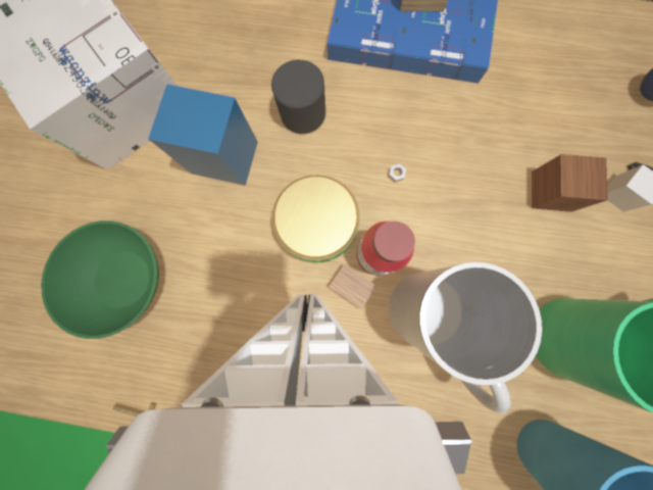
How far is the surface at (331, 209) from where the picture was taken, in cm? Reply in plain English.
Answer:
The surface at (331, 209) has a depth from the camera of 28 cm.
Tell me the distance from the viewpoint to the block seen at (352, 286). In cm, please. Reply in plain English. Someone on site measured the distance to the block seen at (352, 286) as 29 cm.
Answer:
Relative to the camera, the block seen at (352, 286) sits at a depth of 29 cm.
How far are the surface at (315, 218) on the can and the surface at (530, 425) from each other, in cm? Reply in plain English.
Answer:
Going straight from the surface at (315, 218) on the can to the surface at (530, 425) covers 28 cm.
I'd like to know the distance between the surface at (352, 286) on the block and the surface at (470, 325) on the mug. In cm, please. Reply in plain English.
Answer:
A string stretched from the surface at (352, 286) on the block to the surface at (470, 325) on the mug would measure 11 cm.
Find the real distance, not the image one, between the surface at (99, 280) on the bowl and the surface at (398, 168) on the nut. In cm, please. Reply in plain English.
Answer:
The direct distance between the surface at (99, 280) on the bowl and the surface at (398, 168) on the nut works out to 34 cm.
